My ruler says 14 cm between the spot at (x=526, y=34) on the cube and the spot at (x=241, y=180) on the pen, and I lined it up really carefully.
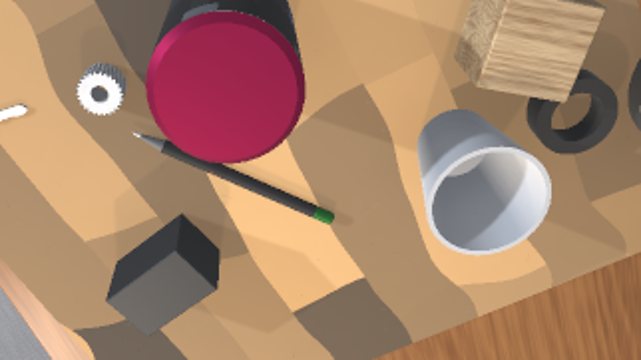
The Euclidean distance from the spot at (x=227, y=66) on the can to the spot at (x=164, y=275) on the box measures 13 cm.
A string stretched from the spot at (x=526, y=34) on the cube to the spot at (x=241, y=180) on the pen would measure 14 cm.
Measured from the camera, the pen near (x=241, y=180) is 34 cm away.
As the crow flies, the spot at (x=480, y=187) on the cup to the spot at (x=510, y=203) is 2 cm.
